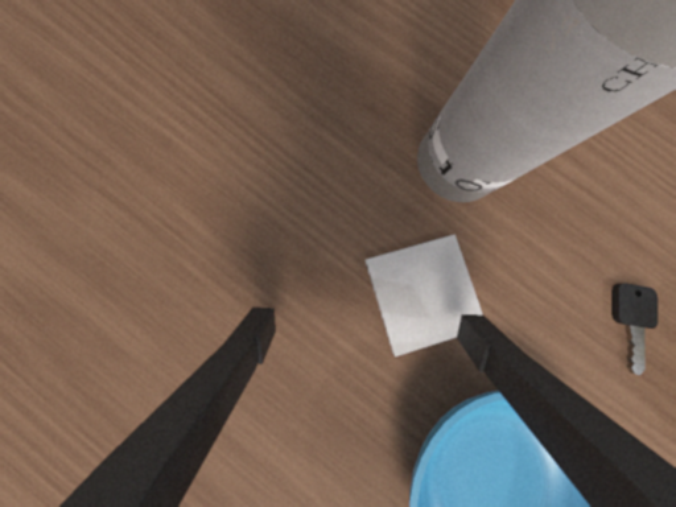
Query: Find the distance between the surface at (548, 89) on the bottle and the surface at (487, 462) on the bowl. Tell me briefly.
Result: ~15.5cm
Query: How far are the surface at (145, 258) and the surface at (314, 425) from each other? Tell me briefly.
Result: Estimated: 12cm.
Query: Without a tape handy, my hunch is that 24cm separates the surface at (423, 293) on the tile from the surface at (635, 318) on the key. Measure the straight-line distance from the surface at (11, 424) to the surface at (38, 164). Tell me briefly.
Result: 12.7cm or so.
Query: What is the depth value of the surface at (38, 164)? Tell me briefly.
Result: About 12.9cm from the camera.
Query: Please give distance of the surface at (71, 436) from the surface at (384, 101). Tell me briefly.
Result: Close to 23.4cm.
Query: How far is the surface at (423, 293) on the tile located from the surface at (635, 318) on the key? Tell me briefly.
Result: Looks like 11.7cm.
